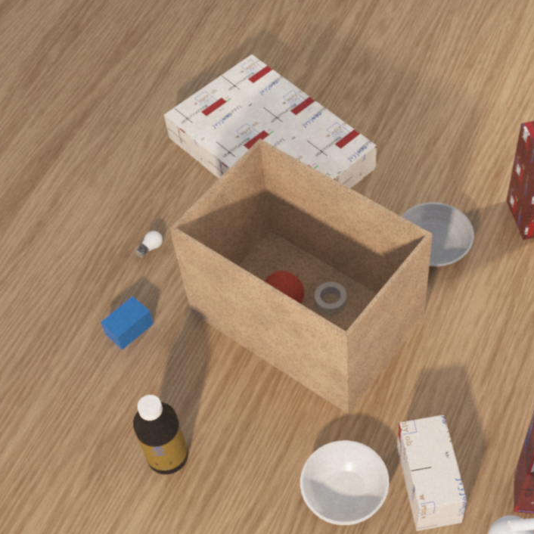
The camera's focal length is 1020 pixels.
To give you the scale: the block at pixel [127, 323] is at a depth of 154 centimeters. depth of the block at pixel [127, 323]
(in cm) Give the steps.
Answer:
Distance = 154.0 cm (as stated)
So the depth is 154.0 cm.
